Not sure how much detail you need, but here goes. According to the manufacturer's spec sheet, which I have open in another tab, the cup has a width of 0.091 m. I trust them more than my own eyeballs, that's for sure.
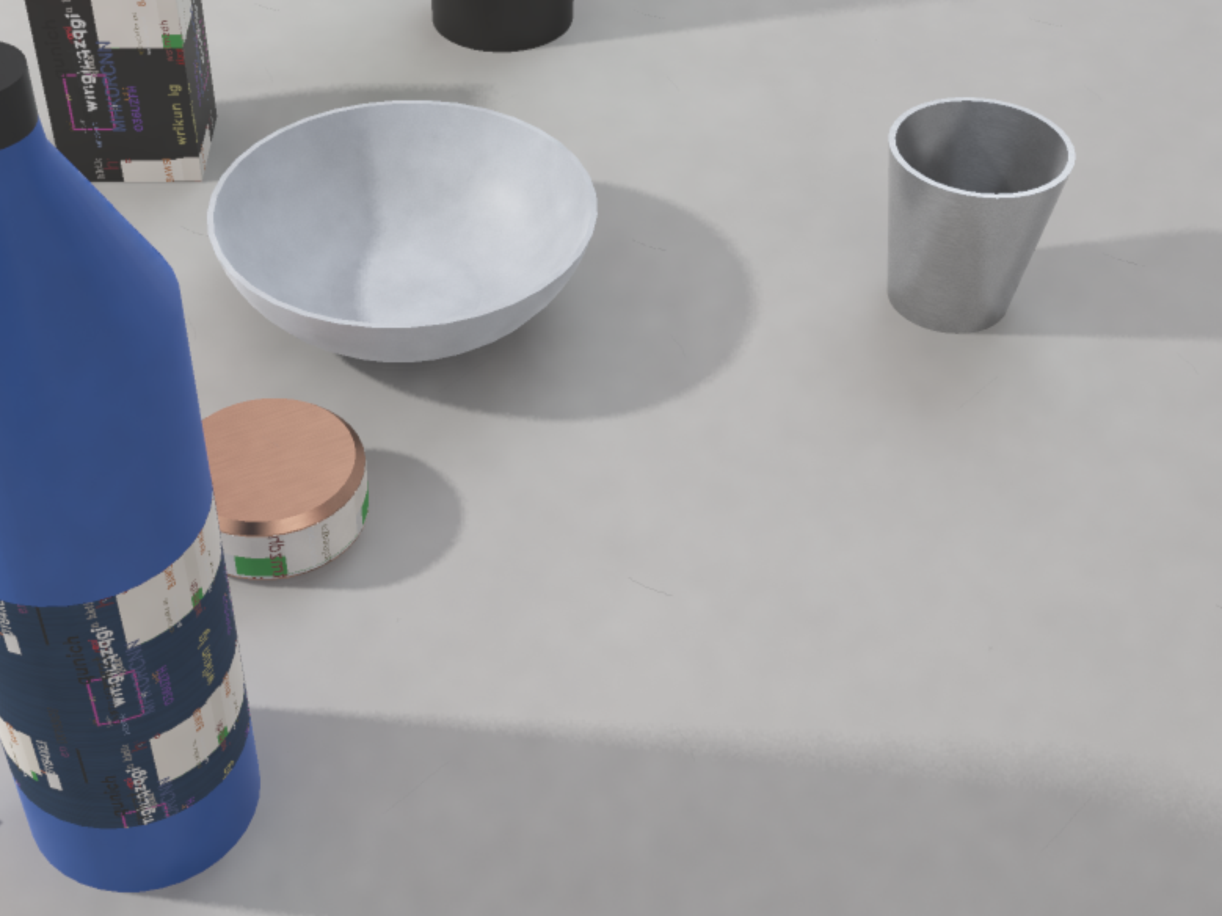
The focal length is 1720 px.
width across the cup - 0.091 m
